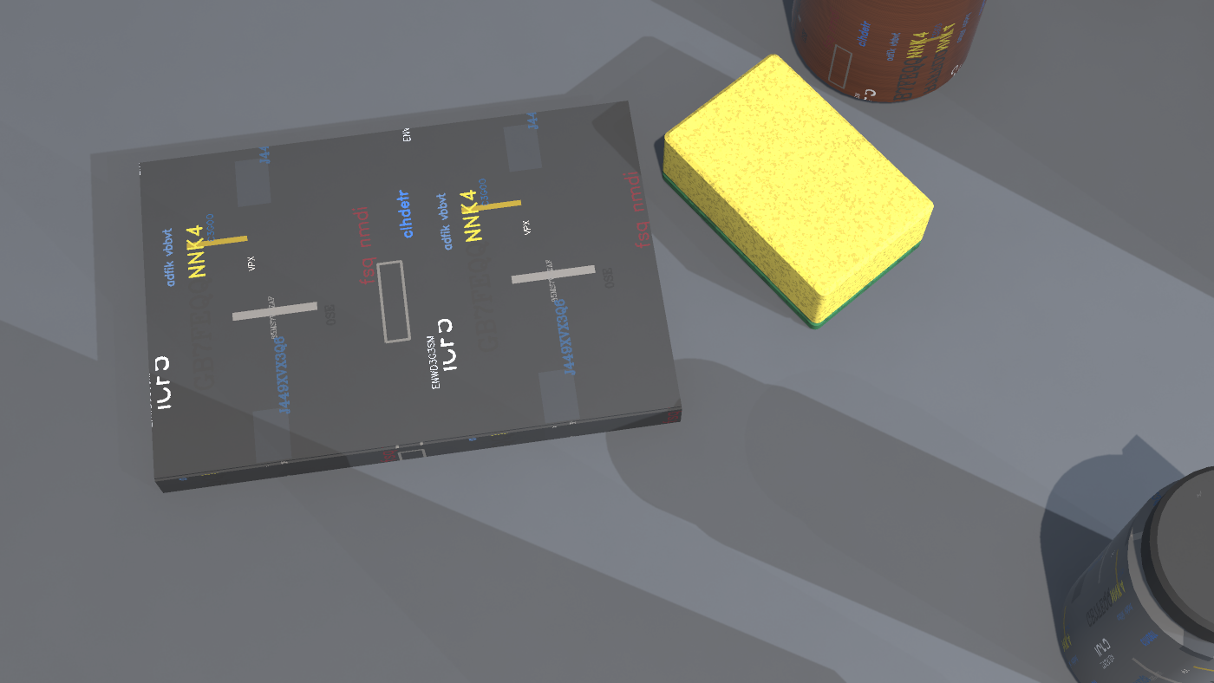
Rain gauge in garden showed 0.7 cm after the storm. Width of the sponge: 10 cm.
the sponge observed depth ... 101.7 cm
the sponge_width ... 10 cm
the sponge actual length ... 14.4 cm
